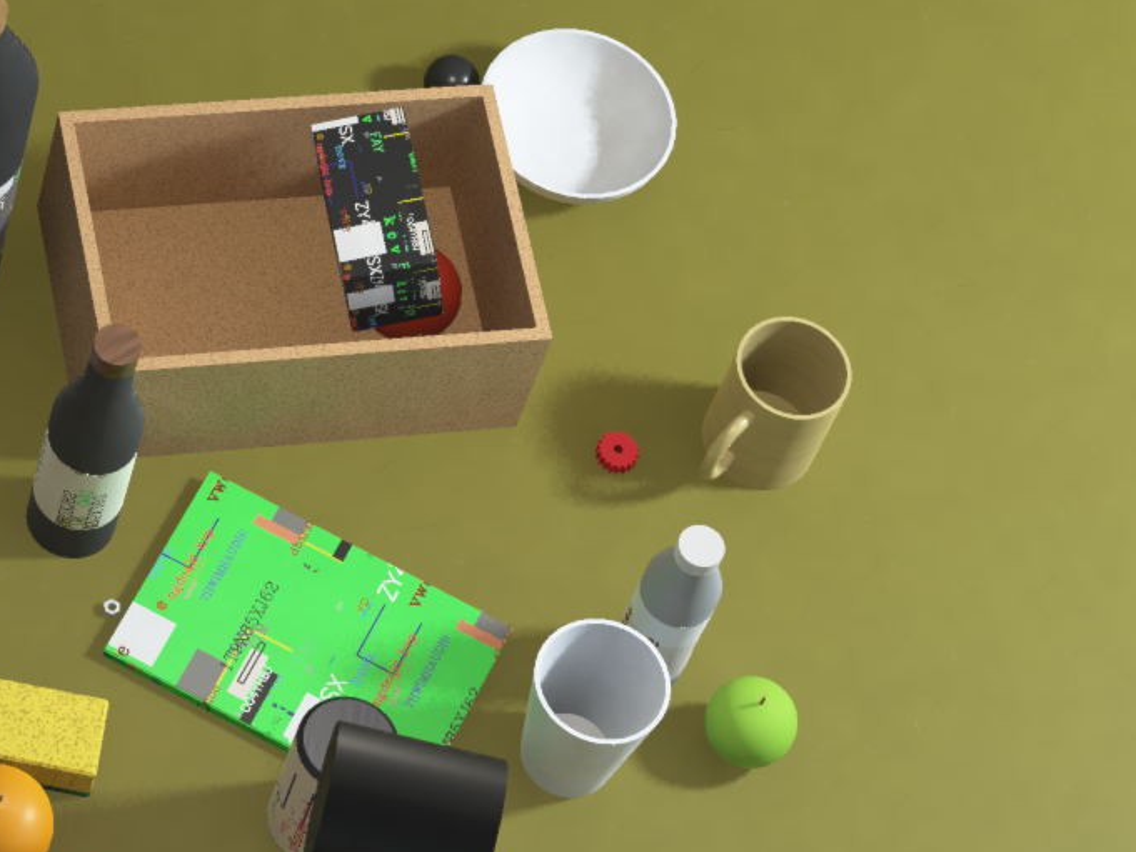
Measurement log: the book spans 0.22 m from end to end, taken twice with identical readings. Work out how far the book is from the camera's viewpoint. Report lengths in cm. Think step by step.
Real size ~ 22.0 cm (from the question)
Edges: (155, 563), (461, 722)
Size in the image = sqrt((461 - 155)**2 + (722 - 563)**2) = 345 px
Focal length ~ 4980 px
Depth = focal length * real size / size in the image = 4980 * 22.0 / 345 = 317.6 cm
